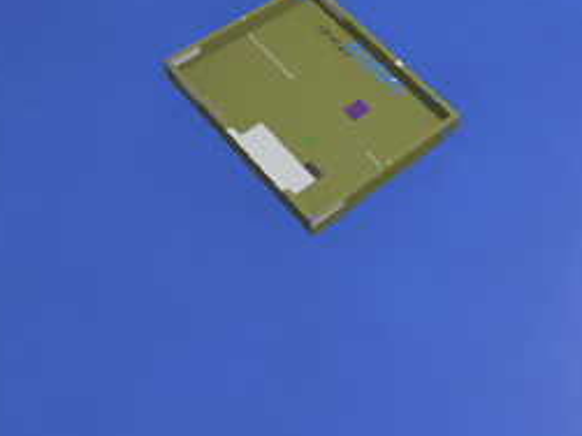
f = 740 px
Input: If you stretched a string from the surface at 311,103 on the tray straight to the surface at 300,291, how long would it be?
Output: ~3.7 in
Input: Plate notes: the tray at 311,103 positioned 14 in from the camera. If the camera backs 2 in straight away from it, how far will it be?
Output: 16 in
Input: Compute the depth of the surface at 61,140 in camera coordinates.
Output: ~14 in
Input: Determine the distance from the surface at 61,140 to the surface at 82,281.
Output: ~2.8 in
